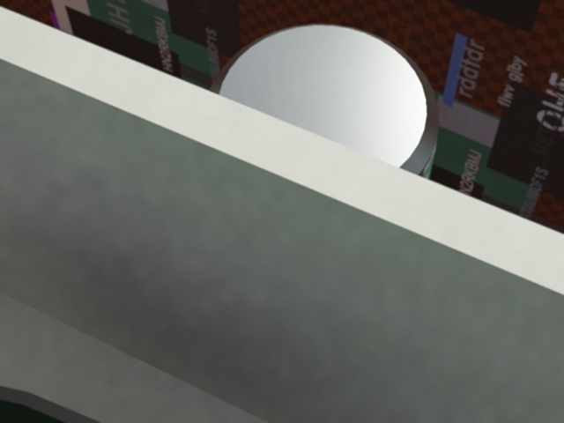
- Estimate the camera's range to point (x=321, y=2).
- roughly 78.5 centimetres
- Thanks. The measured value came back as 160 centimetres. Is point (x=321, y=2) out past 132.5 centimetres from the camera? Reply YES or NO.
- YES
